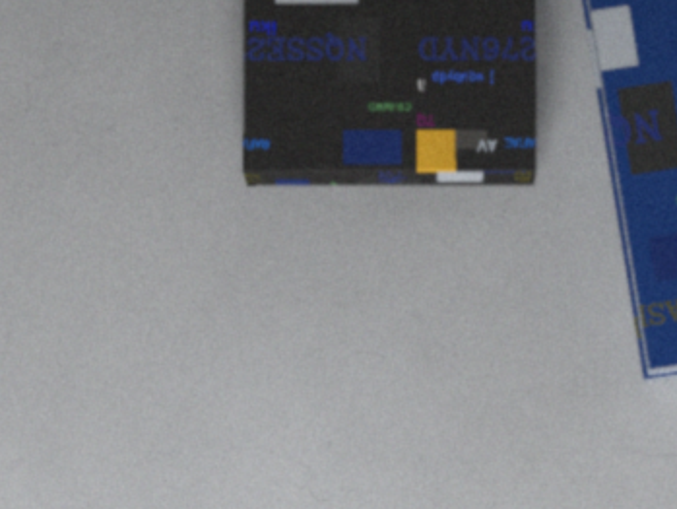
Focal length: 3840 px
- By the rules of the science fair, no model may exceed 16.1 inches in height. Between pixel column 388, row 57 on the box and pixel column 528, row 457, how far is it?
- around 5.2 inches
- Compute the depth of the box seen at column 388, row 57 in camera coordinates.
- around 46.4 inches
